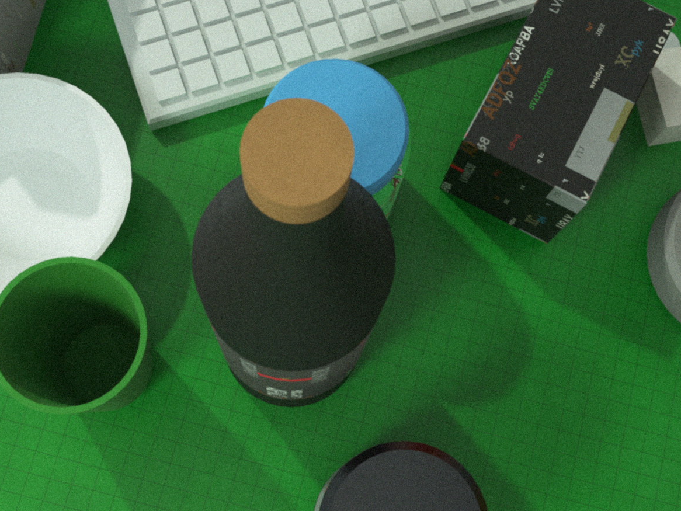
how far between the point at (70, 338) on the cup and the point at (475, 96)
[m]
0.269 metres
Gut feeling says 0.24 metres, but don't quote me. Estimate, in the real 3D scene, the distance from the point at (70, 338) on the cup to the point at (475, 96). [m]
0.269 metres
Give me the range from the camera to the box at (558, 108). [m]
0.51 metres
